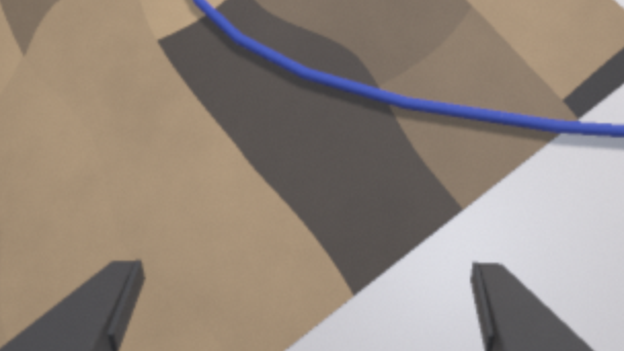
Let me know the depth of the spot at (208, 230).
27.2 centimetres
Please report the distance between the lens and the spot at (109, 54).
31.1 centimetres
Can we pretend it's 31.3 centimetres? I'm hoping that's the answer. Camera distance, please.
31.1 centimetres
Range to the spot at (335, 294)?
25 centimetres
